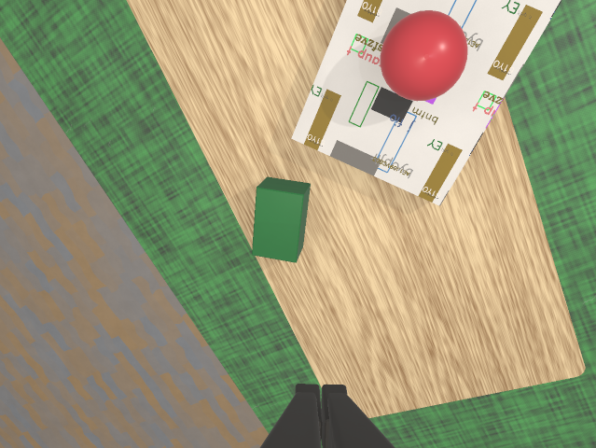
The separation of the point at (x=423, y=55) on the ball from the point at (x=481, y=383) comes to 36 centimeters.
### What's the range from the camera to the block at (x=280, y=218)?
39.5 centimeters

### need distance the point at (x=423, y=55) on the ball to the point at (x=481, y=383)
36 centimeters

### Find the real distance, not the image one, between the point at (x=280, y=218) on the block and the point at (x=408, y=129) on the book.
13.9 centimeters

